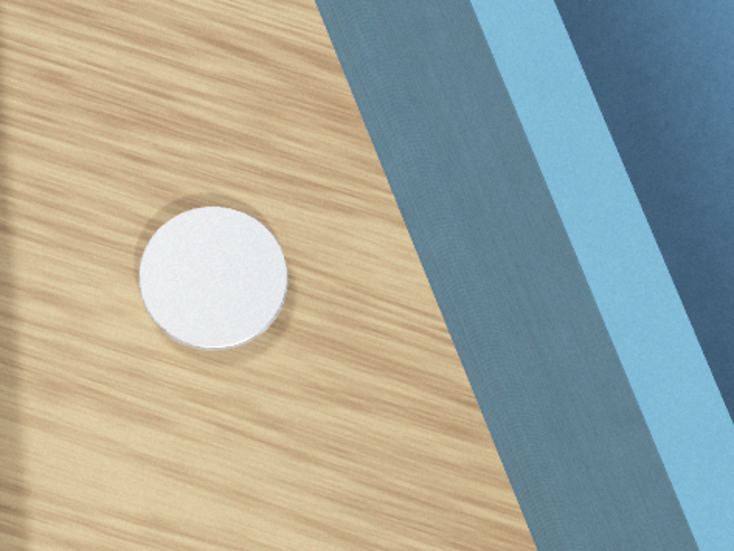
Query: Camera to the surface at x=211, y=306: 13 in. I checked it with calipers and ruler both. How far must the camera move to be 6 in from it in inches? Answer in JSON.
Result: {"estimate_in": 7}
